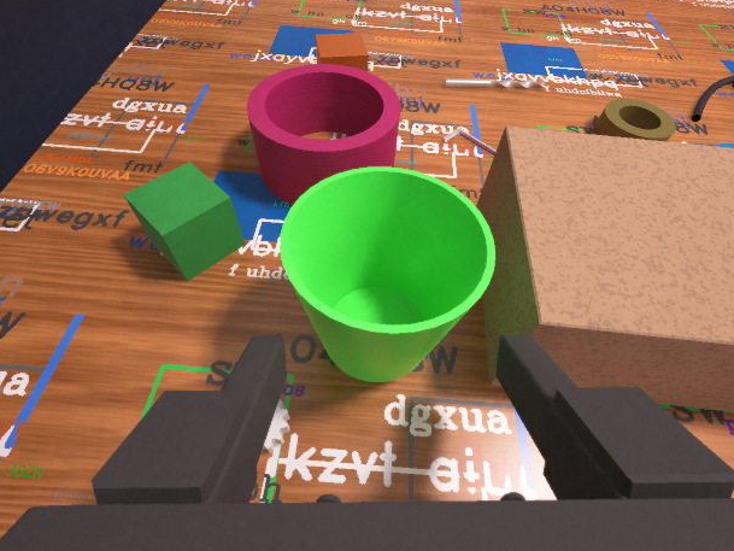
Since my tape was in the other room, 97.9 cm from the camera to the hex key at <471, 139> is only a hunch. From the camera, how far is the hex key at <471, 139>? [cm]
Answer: 31.7 cm
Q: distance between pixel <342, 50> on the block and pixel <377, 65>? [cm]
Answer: 7.2 cm
